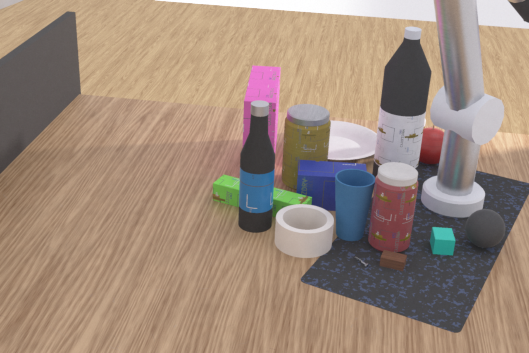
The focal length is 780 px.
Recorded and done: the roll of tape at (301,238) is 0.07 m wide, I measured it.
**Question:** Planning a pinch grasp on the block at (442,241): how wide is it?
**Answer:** 0.03 m wide.

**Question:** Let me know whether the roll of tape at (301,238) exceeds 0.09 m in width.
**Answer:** no

